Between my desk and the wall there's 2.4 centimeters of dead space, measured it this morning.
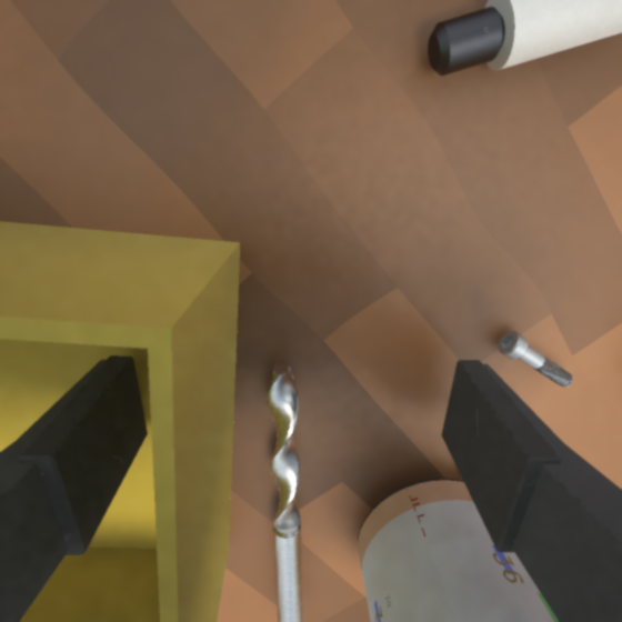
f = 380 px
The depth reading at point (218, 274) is 7 centimeters.
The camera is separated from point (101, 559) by 12 centimeters.
